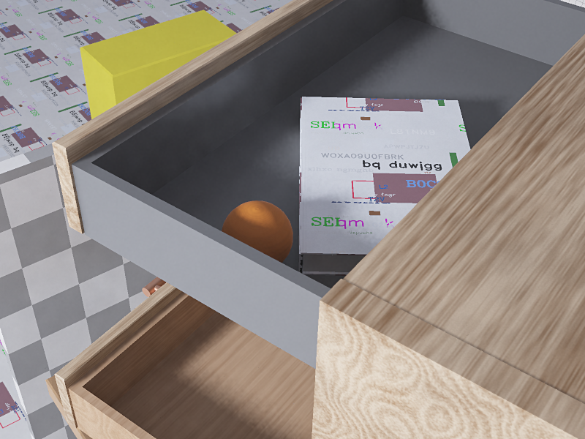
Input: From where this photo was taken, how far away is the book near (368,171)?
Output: ~54.6 cm.
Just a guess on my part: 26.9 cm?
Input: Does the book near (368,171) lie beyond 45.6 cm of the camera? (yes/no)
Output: Yes.
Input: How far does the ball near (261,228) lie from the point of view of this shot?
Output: ~46.9 cm.
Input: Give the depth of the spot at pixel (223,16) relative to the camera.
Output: ~313.9 cm.
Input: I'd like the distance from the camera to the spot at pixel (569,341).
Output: ~34.9 cm.
